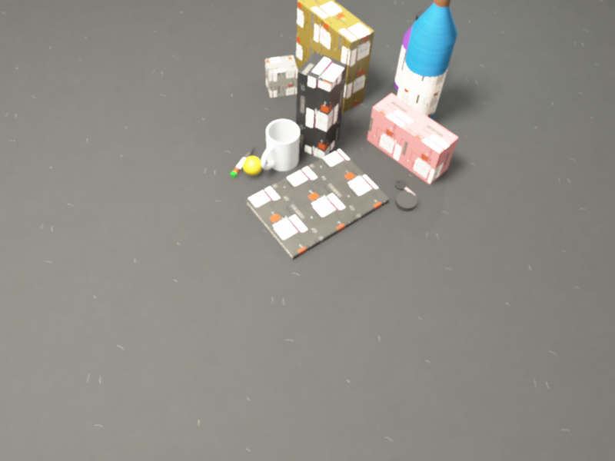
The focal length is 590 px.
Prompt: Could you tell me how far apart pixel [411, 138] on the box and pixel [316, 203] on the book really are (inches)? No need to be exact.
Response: 9 inches

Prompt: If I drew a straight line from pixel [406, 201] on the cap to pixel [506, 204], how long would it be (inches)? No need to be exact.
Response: 8 inches

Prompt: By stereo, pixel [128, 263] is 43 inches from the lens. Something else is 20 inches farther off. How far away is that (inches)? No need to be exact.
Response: 63 inches

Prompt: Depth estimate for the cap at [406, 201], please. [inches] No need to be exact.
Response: 46 inches

